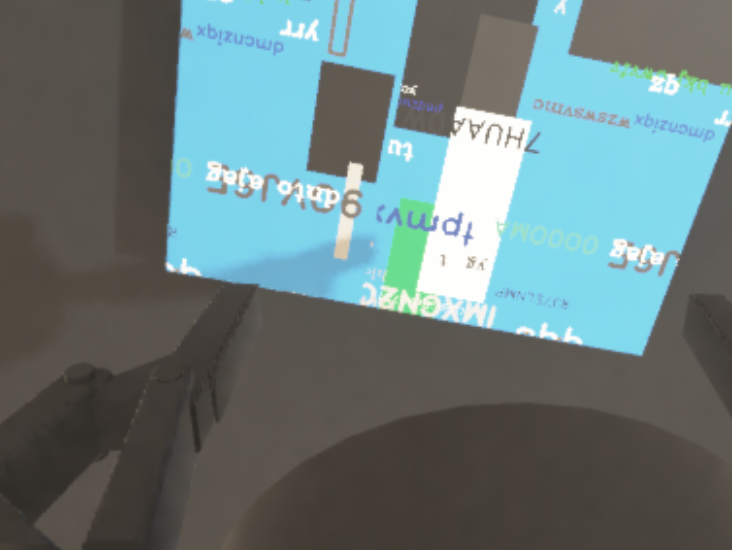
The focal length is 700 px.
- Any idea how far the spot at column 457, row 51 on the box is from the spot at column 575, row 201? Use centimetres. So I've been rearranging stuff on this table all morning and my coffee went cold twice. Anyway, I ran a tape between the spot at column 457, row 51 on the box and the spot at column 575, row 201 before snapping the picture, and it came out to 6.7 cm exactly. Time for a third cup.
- 6.7 cm
